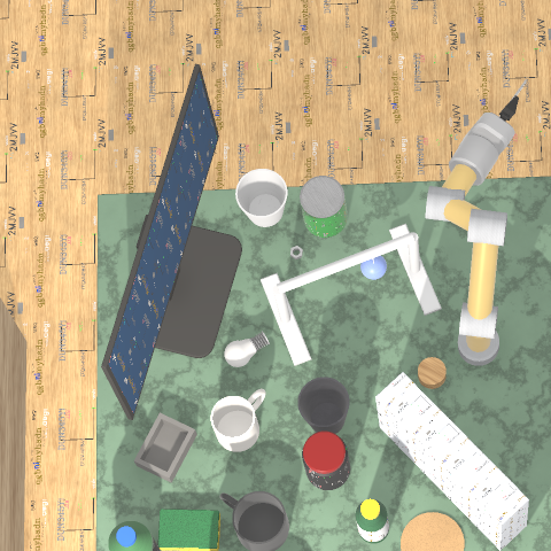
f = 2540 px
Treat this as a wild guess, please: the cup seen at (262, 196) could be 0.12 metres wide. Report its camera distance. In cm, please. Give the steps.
True size ≈ 8.9 cm
Opposite edges: (235, 198), (286, 198)
Apparent size = 286 - 235 = 51 px
Depth = focal length × true size / apparent size = 2540 × 8.9 / 51 = 443.3 cm
